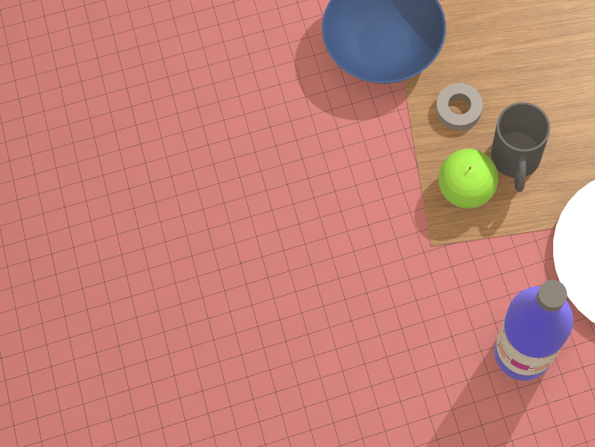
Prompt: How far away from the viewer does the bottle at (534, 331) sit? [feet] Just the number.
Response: 4.1

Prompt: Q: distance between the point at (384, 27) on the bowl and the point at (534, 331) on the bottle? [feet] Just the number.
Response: 1.8

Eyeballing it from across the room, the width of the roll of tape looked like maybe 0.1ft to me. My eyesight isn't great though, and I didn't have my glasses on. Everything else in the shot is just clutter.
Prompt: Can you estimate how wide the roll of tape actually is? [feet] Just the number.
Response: 0.2

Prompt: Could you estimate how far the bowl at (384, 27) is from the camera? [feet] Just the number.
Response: 5.3

